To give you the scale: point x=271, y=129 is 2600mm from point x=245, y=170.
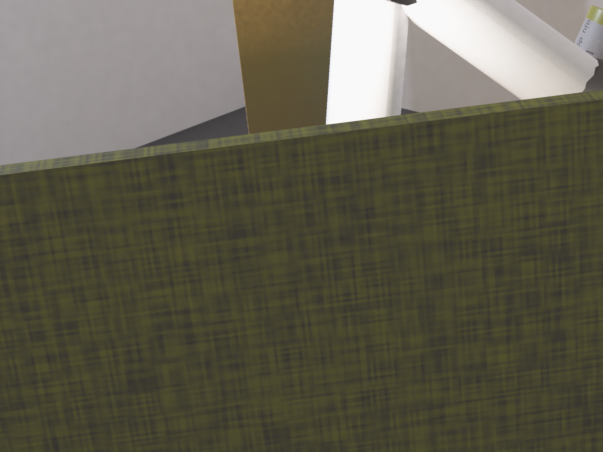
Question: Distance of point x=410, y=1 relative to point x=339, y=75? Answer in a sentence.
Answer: It comes to 133mm.

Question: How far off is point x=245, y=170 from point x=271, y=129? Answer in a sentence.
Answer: I get 2600mm.

